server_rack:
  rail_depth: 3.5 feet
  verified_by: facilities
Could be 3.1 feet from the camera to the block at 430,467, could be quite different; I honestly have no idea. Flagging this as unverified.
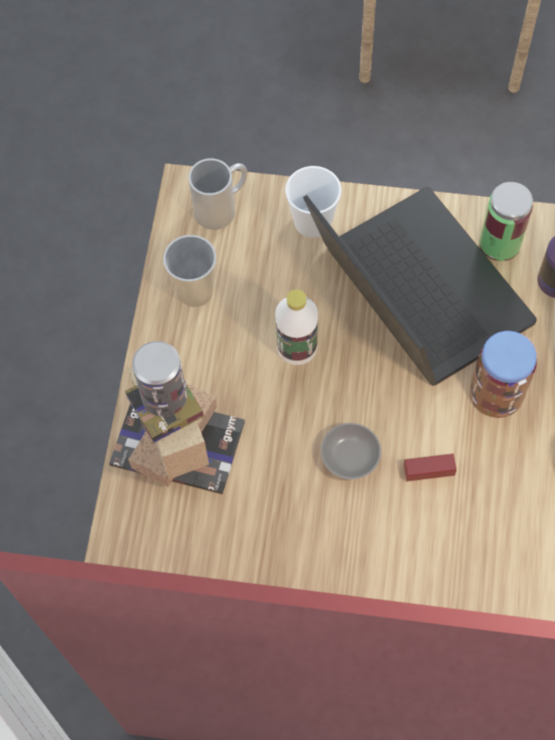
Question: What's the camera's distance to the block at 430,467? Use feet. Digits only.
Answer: 6.4

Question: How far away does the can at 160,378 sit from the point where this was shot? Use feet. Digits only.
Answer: 5.7

